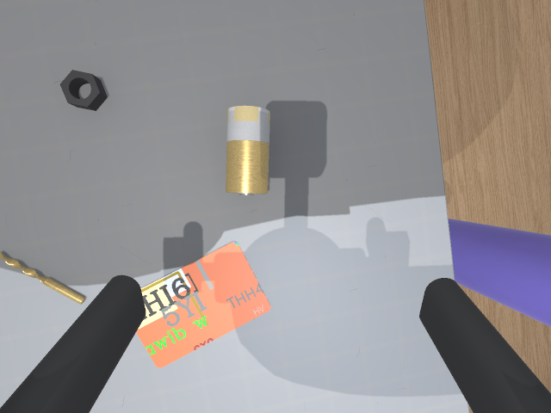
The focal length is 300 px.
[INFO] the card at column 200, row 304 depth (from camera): 0.199 metres
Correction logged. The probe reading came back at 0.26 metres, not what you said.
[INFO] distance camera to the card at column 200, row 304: 0.26 metres
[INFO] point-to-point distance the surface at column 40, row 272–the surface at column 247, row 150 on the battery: 0.2 metres
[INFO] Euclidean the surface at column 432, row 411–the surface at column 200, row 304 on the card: 0.25 metres
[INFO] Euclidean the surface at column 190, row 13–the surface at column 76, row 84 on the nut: 0.107 metres
